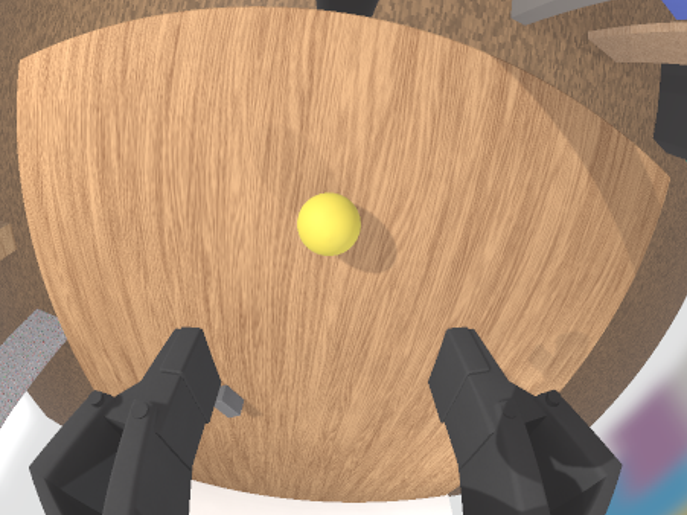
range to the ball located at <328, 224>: 9 inches
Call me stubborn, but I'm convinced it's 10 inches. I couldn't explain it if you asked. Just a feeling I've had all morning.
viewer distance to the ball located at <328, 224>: 9 inches
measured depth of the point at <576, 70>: 36 inches
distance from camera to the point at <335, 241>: 9 inches
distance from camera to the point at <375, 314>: 13 inches
